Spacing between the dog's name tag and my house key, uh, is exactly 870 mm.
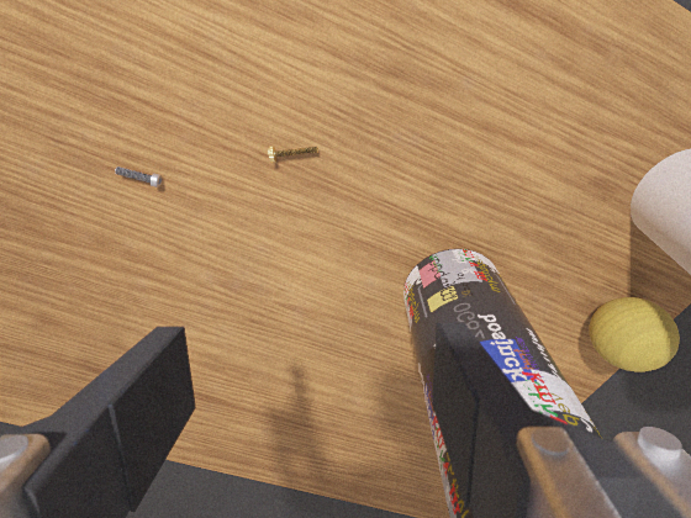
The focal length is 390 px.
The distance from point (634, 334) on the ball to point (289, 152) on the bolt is 193 mm.
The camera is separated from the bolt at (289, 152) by 175 mm.
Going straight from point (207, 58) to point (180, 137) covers 37 mm.
